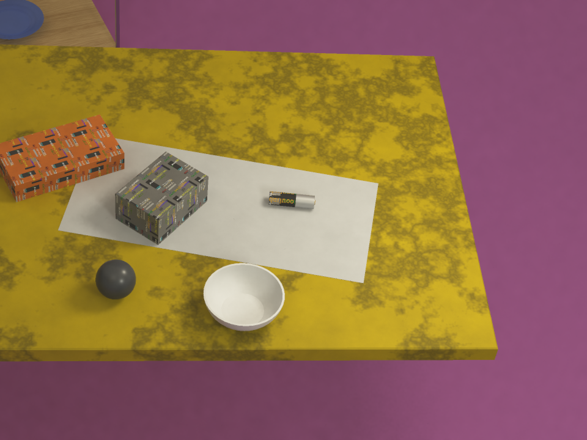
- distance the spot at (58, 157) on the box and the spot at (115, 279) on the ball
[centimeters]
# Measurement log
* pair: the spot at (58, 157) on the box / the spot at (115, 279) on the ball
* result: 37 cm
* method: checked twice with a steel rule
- 37 cm
